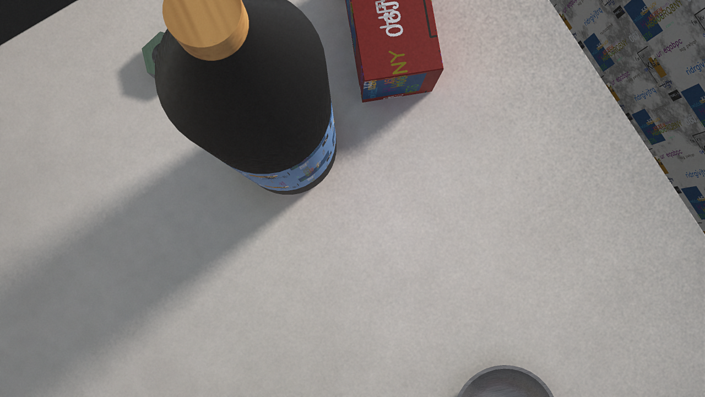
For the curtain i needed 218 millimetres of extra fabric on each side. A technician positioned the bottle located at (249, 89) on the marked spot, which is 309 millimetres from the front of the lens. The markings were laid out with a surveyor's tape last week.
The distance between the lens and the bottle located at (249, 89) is 309 millimetres.
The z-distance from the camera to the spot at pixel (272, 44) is 307 millimetres.
